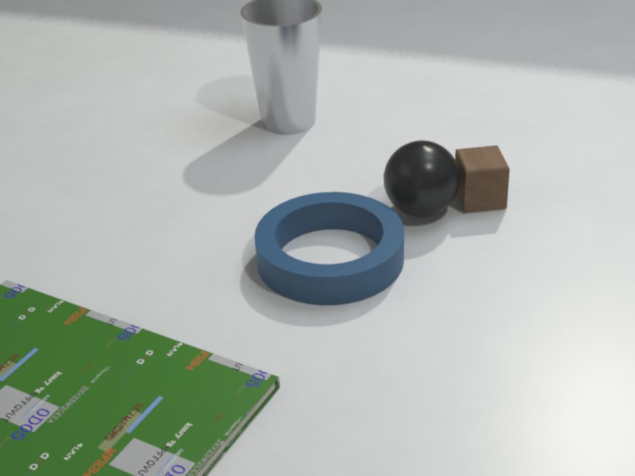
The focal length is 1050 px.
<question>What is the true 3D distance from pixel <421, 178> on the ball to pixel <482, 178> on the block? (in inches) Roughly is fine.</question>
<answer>2 in</answer>
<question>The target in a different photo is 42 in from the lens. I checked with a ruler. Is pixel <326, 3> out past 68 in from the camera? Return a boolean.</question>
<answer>false</answer>
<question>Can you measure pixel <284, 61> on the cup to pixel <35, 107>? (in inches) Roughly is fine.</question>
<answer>10 in</answer>
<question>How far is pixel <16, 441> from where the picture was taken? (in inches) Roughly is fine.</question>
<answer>24 in</answer>
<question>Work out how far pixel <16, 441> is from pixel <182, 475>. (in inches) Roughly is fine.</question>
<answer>4 in</answer>
